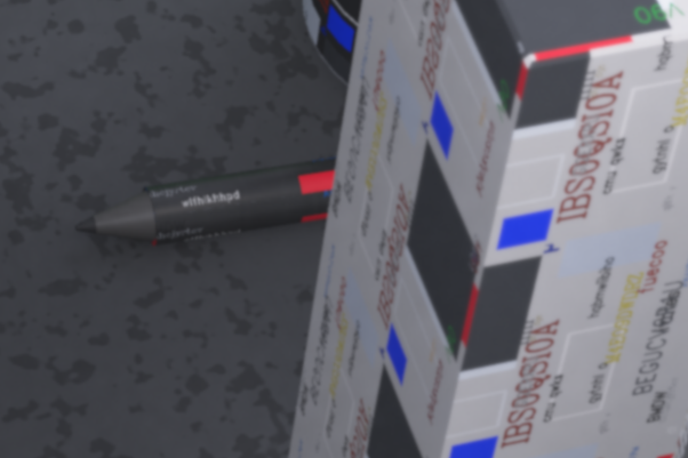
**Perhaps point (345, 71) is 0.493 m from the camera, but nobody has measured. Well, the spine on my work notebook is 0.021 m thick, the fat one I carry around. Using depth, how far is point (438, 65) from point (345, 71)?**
0.206 m

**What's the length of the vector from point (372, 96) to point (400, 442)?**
0.067 m

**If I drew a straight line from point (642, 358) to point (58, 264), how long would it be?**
0.179 m

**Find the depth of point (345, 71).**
0.768 m

